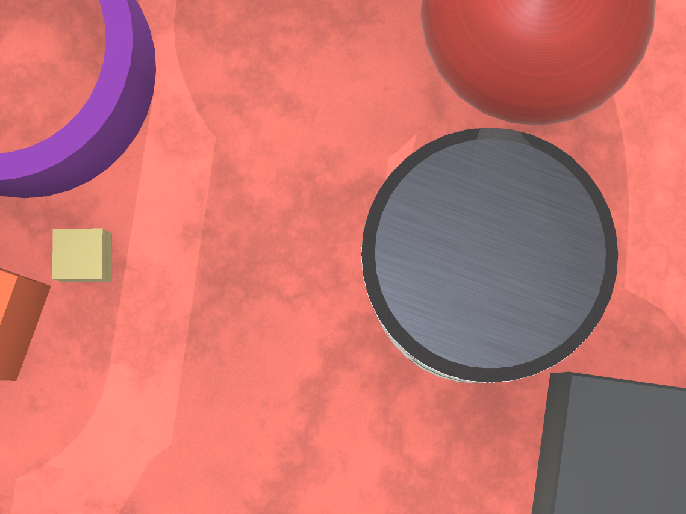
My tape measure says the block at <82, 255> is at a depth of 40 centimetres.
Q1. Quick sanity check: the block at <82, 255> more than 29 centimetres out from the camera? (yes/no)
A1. Yes.

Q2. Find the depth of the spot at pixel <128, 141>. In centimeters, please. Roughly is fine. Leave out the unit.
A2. 41

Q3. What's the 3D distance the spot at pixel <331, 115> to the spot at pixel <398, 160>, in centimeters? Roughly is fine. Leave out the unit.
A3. 2

